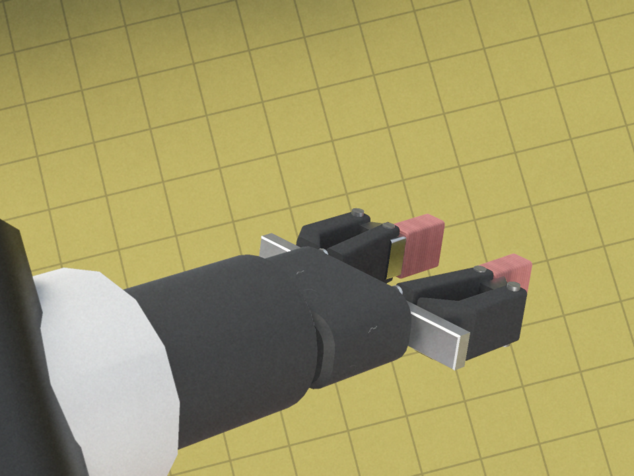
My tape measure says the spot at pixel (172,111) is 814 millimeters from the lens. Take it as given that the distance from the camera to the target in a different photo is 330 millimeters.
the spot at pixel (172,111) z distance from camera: 814 millimeters.
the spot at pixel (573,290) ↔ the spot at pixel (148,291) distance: 308 millimeters.
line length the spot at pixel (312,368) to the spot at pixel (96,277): 72 millimeters.
